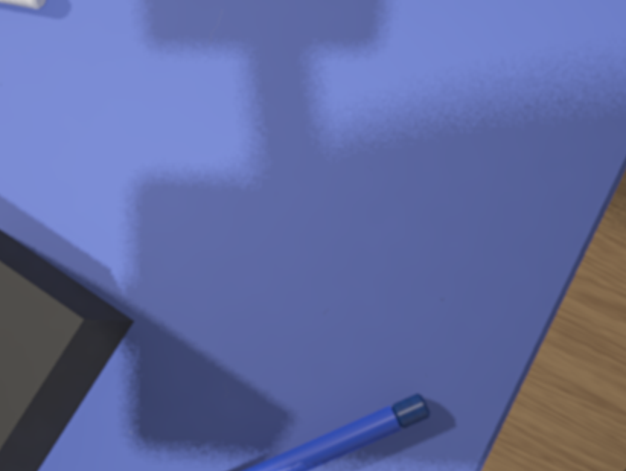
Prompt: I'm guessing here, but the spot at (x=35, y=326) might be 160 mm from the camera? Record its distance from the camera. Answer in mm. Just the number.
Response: 178

